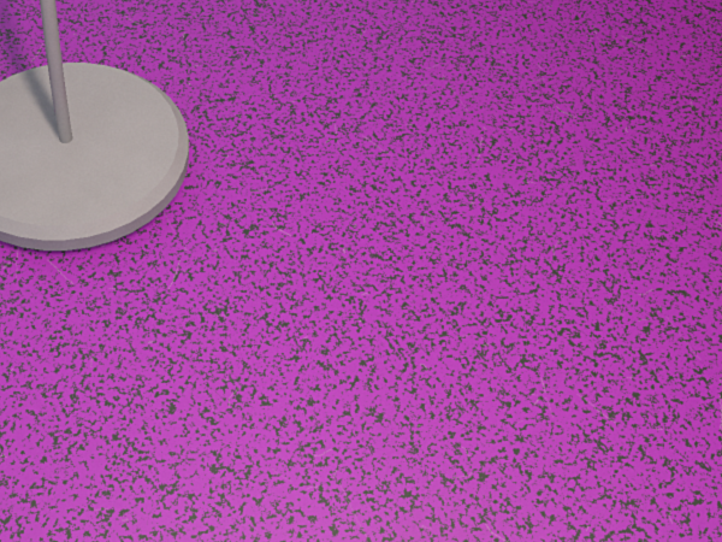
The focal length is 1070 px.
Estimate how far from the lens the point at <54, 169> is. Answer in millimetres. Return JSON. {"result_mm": 528}
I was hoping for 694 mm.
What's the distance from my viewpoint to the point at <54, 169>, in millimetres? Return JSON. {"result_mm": 528}
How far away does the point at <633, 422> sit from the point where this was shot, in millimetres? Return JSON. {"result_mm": 492}
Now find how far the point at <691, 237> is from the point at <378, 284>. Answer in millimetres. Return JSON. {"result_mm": 165}
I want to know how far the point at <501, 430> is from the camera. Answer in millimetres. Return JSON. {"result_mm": 483}
